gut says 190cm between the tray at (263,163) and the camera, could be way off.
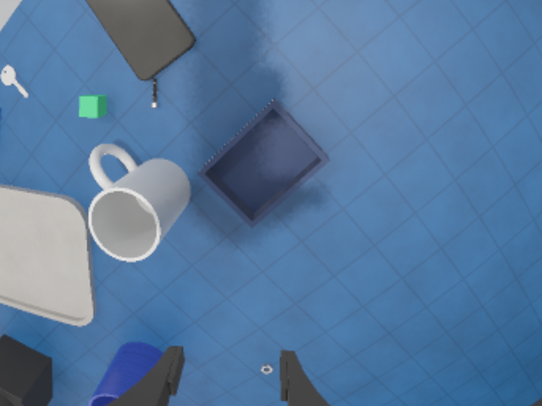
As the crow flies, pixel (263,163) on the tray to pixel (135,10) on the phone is 19.8cm.
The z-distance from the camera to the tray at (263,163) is 38.2cm.
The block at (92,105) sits 35.1cm from the camera.
